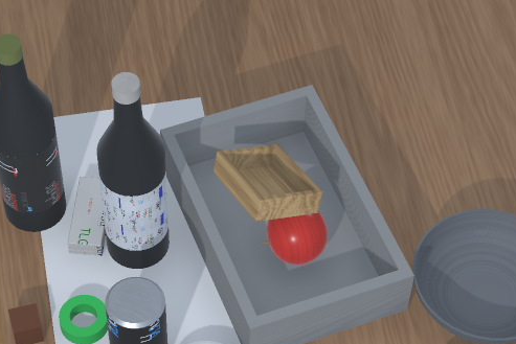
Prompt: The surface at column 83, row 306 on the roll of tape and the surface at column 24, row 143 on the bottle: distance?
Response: 0.21 metres

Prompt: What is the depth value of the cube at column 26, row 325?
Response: 1.71 metres

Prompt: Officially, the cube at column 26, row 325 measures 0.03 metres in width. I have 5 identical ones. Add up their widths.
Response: 0.15 metres

